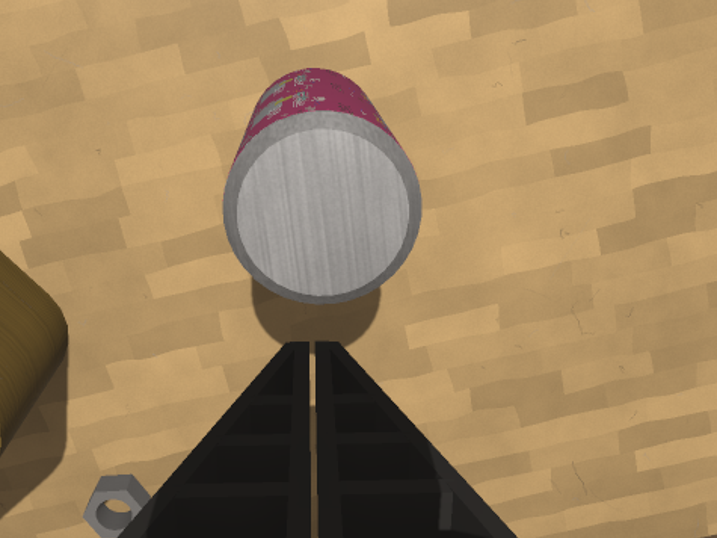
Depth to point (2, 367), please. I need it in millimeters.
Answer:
288 millimetres
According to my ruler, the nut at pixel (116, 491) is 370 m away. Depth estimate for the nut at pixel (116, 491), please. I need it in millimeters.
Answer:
About 369 millimetres, going by the photo. Is 370 m a typo?
